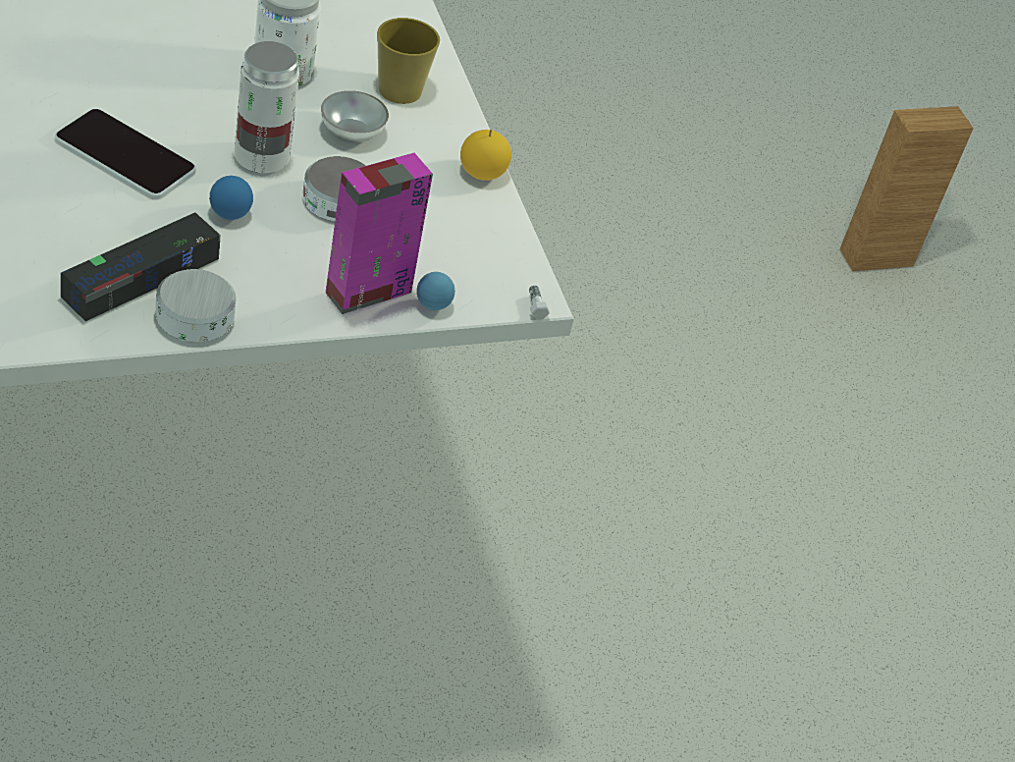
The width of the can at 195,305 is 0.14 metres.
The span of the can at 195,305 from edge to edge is 0.14 metres.
